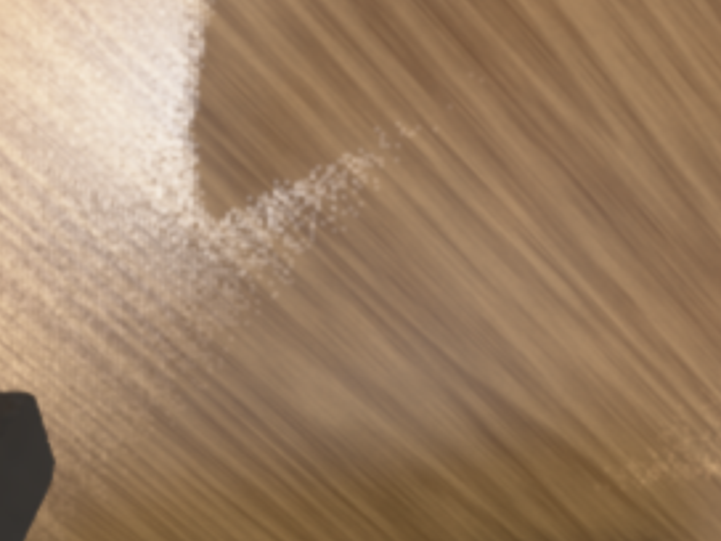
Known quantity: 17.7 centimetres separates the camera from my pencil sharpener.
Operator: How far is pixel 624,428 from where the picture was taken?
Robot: 12.5 centimetres.
